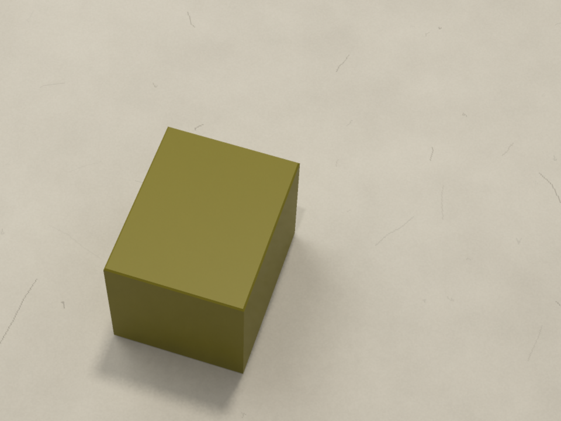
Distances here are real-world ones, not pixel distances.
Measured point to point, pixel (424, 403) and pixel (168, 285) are 9.6cm apart.
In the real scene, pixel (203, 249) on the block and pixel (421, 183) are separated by 10.5cm, point to point.
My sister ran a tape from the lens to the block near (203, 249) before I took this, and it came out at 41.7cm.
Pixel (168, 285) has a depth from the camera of 41cm.
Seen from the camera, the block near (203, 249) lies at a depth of 41.7cm.
